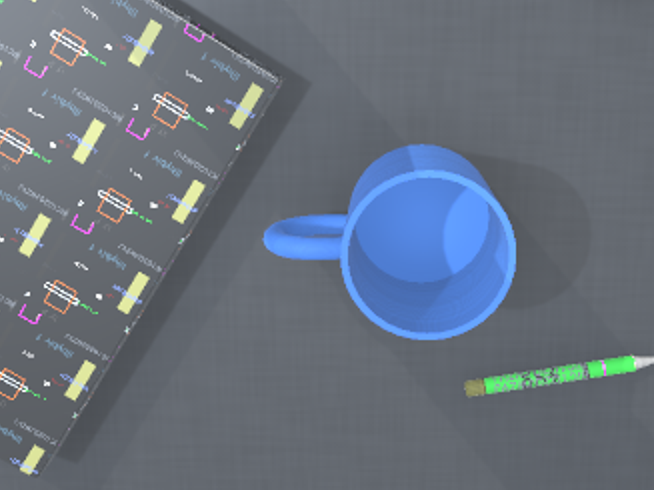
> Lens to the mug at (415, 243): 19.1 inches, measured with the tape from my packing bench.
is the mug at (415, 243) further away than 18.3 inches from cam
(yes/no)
Yes.
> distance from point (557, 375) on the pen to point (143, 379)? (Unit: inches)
9.8
